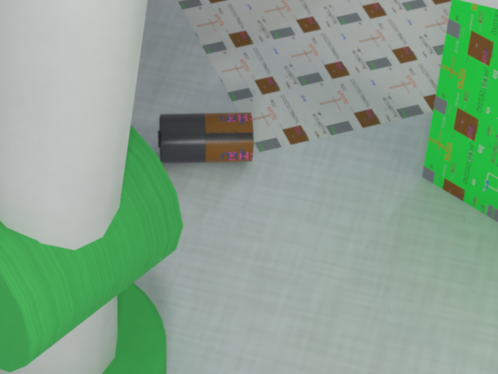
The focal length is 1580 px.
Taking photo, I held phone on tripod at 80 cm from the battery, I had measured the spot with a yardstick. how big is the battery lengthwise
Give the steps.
Depth = 80.0 cm (as stated)
Edges: (158, 138), (253, 136)
Apparent span = sqrt((253 - 158)^2 + (138 - 136)^2) = 95 px
Actual span = depth * apparent span / focal length = 80.0 * 95 / 1580 = 4.8 cm
